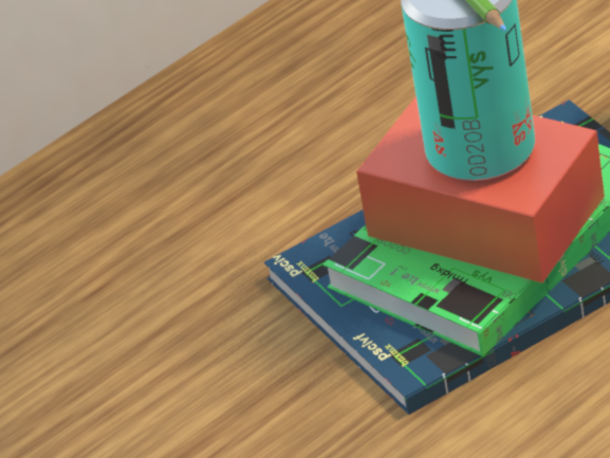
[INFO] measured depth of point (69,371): 2.1 metres
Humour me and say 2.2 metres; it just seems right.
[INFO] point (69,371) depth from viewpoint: 2.1 metres
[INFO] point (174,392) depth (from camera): 2.1 metres
